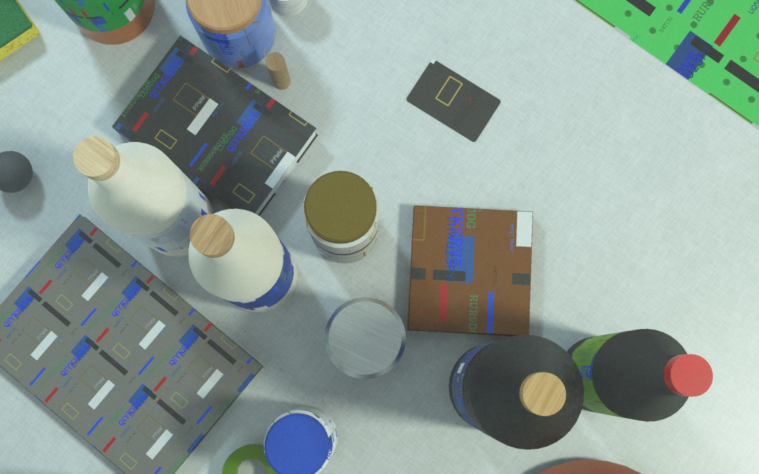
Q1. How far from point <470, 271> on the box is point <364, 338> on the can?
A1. Approximately 15.5 cm.

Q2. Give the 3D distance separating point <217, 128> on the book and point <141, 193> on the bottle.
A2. Close to 22.2 cm.

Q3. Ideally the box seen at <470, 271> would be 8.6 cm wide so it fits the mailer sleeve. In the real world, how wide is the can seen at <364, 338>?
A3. My estimate is 7.3 cm.

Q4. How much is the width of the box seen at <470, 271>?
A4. Approximately 12.1 cm.

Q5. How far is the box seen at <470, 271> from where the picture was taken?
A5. I'd estimate 98.4 cm.

